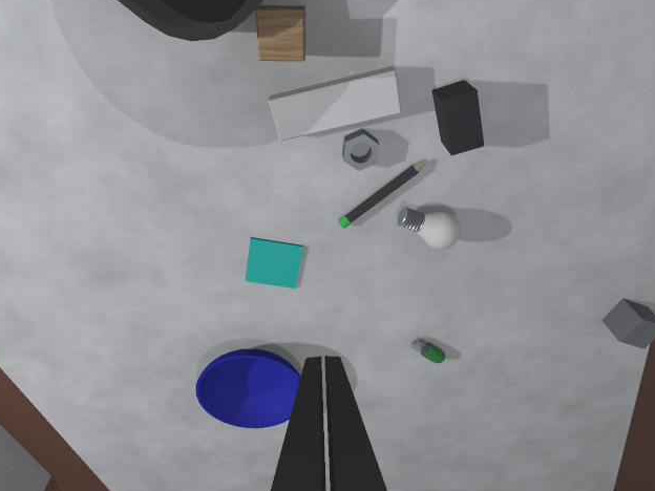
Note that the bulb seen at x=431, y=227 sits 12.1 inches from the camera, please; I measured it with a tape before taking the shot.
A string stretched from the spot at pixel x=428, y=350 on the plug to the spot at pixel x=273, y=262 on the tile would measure 6.3 inches.
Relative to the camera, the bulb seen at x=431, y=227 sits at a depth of 12.1 inches.
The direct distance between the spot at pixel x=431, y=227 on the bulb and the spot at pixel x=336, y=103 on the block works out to 4.2 inches.
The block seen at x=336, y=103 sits 10.6 inches from the camera.
